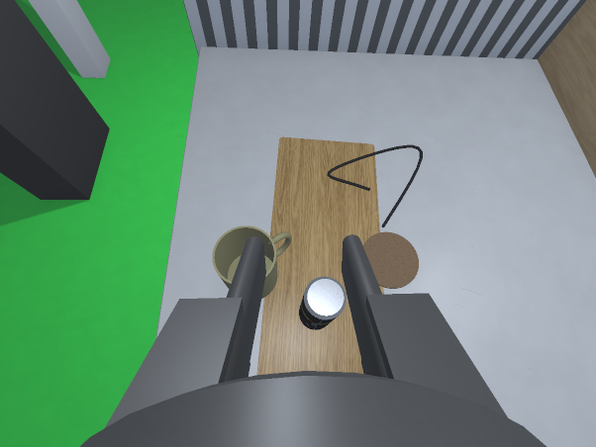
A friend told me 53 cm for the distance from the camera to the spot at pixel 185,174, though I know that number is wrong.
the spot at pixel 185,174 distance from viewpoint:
59 cm
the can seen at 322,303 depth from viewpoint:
37 cm
